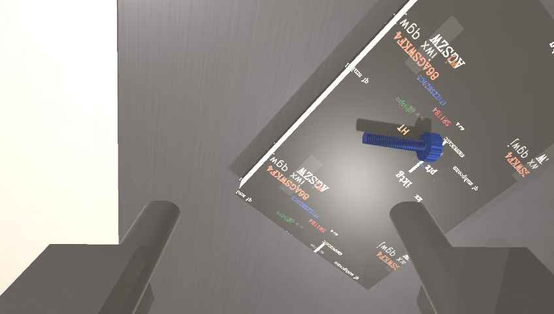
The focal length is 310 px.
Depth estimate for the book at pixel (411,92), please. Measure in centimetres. 19.5 centimetres
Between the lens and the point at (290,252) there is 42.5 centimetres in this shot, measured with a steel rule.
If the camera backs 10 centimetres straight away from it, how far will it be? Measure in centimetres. 52.5 centimetres
